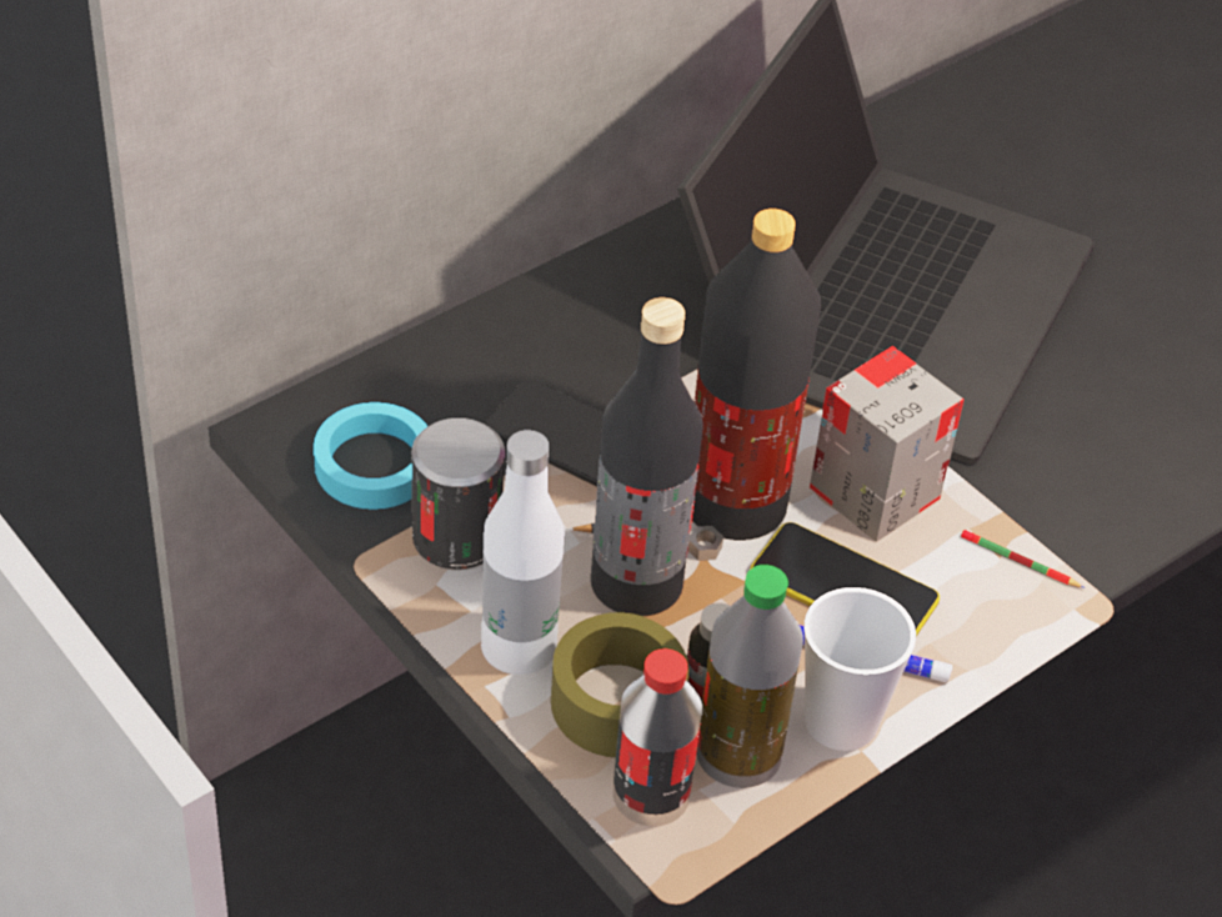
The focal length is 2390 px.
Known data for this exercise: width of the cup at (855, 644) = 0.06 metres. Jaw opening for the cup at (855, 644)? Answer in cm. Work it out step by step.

True size ≈ 6.0 cm, as given
No estimate is needed, so the answer is 6.0 cm.
